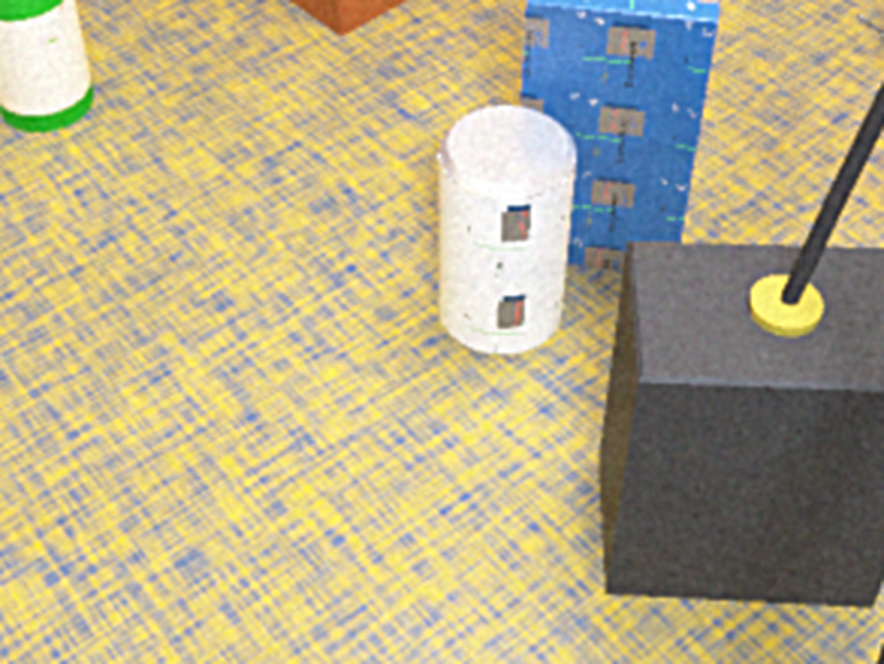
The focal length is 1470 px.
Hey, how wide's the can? 63 millimetres
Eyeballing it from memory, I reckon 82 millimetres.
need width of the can 63 millimetres
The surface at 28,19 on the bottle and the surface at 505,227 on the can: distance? 327 millimetres
